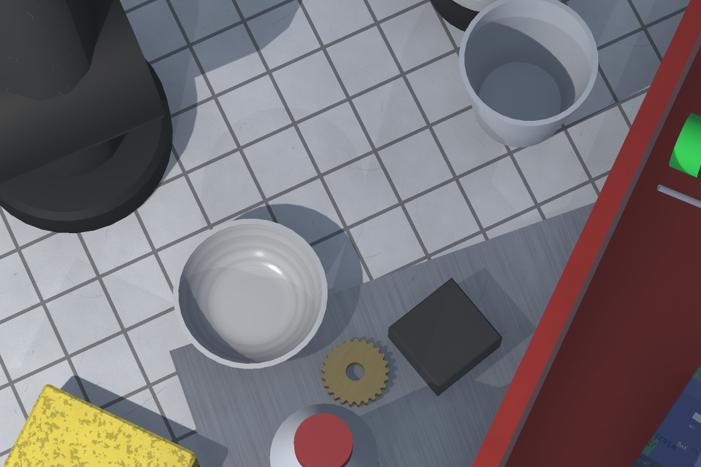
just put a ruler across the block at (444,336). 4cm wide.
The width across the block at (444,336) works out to 4cm.
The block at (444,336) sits 114cm from the camera.
